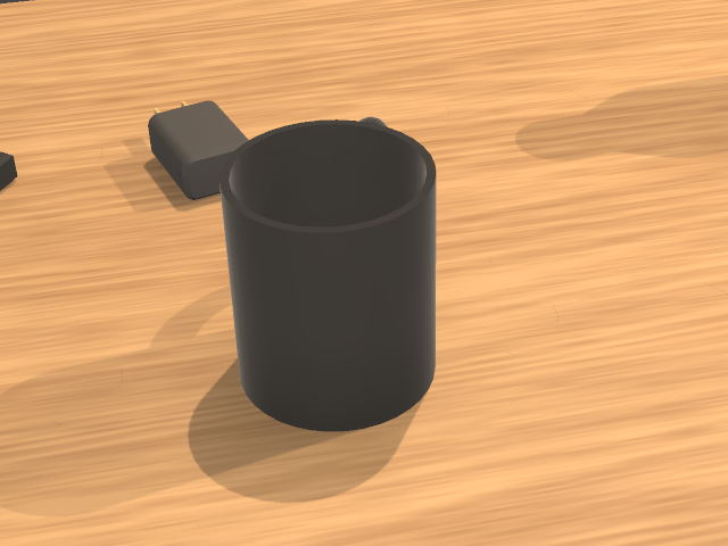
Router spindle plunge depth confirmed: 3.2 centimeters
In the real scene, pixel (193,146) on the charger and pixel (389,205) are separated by 12.4 centimeters, point to point.
